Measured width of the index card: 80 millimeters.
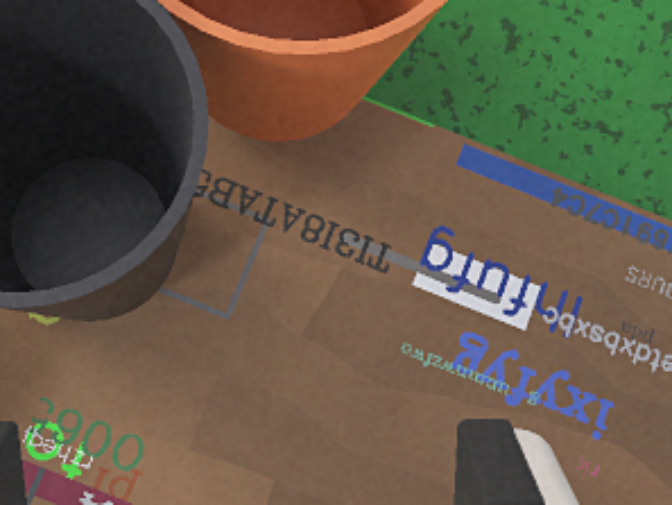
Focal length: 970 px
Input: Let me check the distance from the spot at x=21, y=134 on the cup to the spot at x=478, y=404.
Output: Straight line: 155 millimeters.
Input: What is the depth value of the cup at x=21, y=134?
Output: It's roughly 268 millimeters from the lens.
